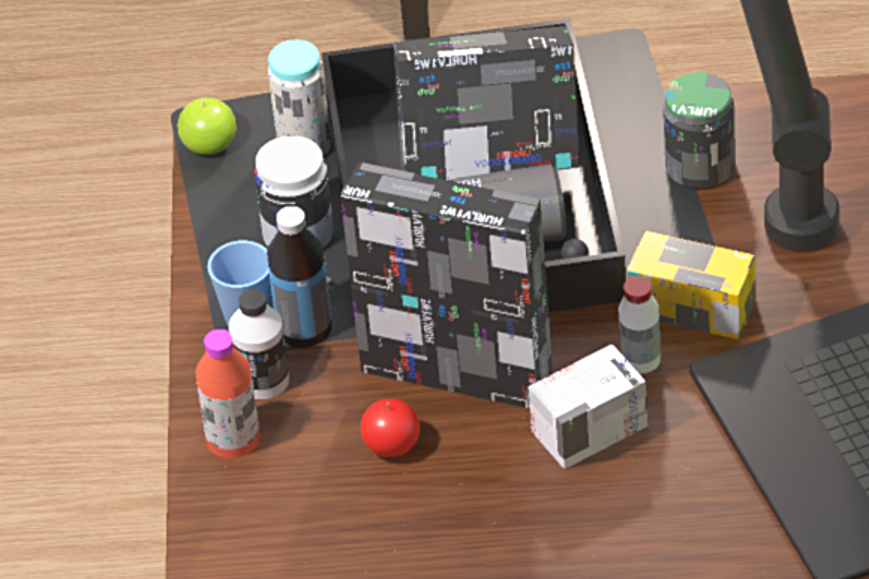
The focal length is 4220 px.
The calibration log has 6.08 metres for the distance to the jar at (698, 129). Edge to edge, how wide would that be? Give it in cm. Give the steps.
Distance from the camera = 608.0 cm, as given
Opposite edges: (663, 131), (734, 128)
Size in pixels = √((734 - 663)² + (131 - 128)²) = 71 px
Actual size = distance from the camera · size in pixels / focal length = 608.0 · 71 / 4220 = 10.2 cm
